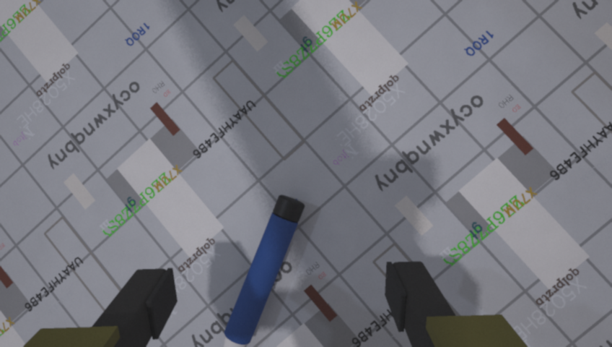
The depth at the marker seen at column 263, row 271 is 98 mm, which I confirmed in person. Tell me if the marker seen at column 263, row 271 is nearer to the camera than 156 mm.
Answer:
yes
